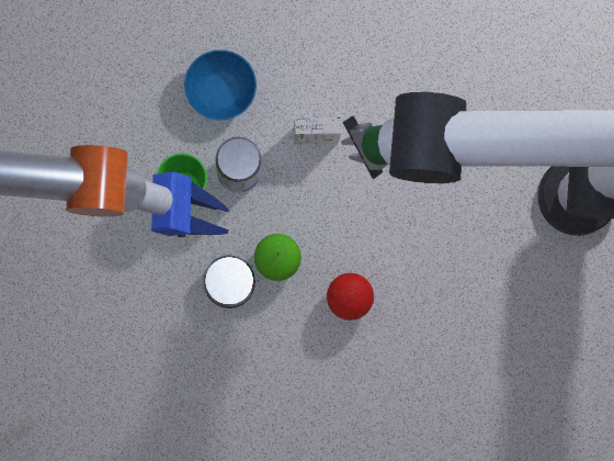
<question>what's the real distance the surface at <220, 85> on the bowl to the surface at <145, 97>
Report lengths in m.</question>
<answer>0.13 metres</answer>
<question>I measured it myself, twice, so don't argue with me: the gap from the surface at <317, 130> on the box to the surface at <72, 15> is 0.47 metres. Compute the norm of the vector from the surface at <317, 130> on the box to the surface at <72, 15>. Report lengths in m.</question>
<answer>0.47 metres</answer>
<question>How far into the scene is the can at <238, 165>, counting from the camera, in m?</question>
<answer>2.35 metres</answer>
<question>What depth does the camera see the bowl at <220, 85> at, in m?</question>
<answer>2.48 metres</answer>
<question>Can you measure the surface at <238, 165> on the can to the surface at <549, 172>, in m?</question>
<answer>0.53 metres</answer>
